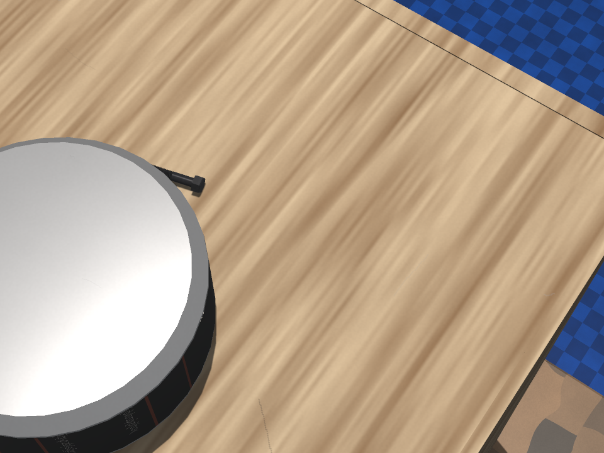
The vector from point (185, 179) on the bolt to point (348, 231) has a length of 5.1 cm.
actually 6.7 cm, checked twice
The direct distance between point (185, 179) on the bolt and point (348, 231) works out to 6.7 cm.
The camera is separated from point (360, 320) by 40.8 cm.
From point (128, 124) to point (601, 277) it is 162.1 cm.
